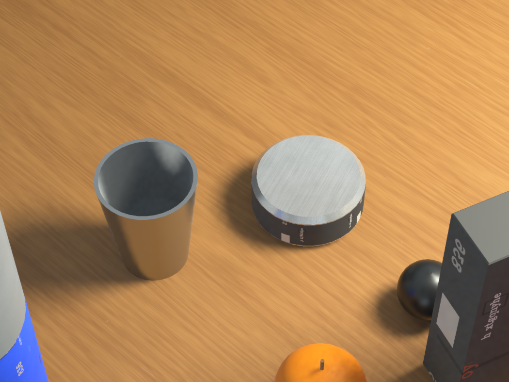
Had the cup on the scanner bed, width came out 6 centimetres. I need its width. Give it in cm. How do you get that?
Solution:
Real span = 6.0 cm (from the question)
No estimate is needed, so the answer is 6.0 cm.
